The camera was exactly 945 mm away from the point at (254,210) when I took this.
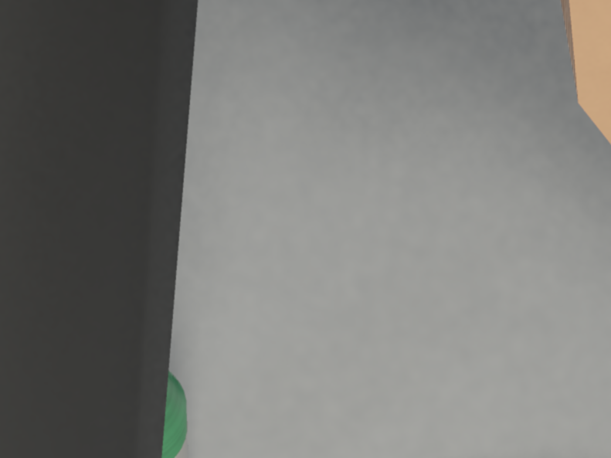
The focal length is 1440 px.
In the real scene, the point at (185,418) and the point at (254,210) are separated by 284 mm, point to point.
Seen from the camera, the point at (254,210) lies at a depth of 945 mm.
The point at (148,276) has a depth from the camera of 291 mm.
